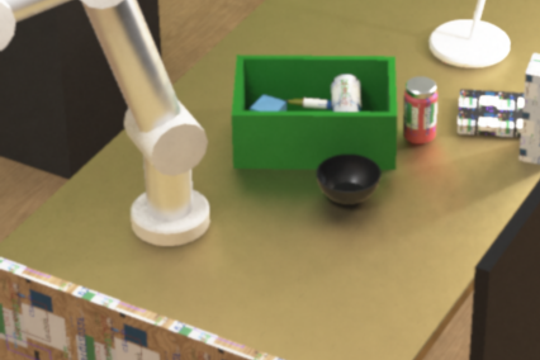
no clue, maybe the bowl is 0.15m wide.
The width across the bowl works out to 0.11m.
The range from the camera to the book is 3.56m.
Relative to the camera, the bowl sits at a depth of 3.4m.
